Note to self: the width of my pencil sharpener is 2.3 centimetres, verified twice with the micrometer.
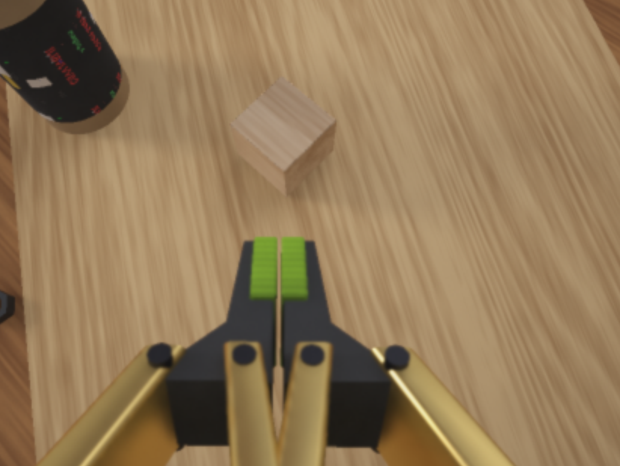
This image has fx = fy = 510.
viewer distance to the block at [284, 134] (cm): 25.5
